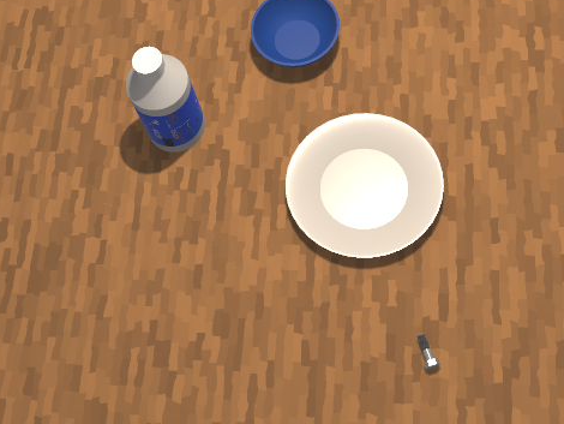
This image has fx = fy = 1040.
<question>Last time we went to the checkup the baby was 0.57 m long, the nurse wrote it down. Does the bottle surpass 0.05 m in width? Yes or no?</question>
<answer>yes</answer>
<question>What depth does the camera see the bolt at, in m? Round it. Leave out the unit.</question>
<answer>0.97</answer>
